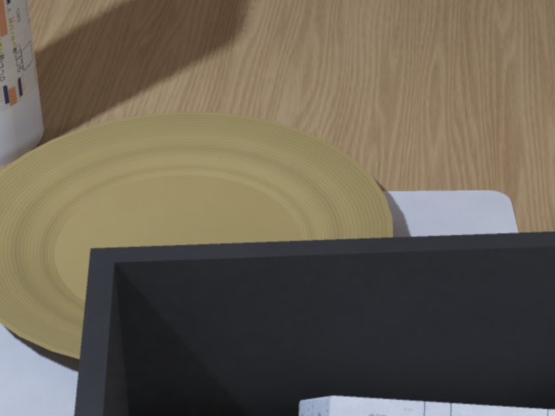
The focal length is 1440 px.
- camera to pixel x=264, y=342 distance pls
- ~675 mm
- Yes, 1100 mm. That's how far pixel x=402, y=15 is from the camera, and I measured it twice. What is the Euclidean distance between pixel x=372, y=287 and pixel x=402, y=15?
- ~475 mm
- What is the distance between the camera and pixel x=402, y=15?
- 1100 mm
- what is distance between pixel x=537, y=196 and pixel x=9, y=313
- ~336 mm
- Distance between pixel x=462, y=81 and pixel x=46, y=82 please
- ~295 mm
